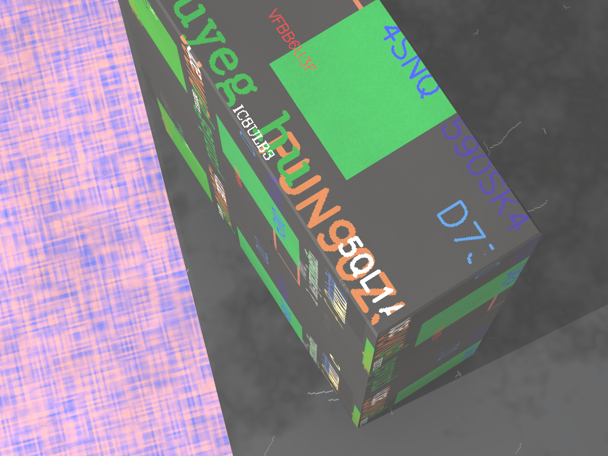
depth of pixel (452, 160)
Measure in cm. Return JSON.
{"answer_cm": 48}

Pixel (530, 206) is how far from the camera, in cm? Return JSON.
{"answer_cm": 69.5}

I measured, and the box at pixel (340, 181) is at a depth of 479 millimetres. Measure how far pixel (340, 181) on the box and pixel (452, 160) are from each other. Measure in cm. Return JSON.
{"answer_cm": 3.3}

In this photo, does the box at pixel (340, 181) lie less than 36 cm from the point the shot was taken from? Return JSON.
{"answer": false}

